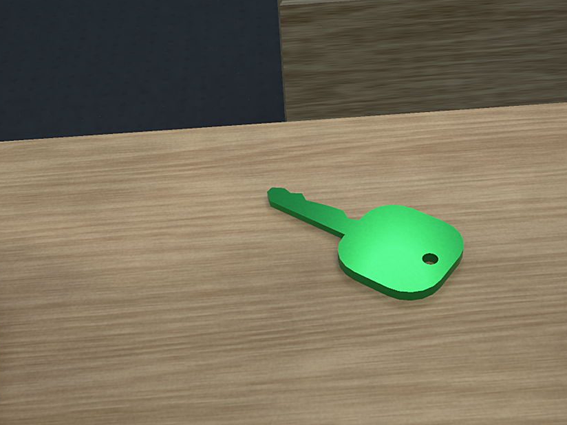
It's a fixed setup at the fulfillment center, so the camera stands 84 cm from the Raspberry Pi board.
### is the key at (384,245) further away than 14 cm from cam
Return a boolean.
true

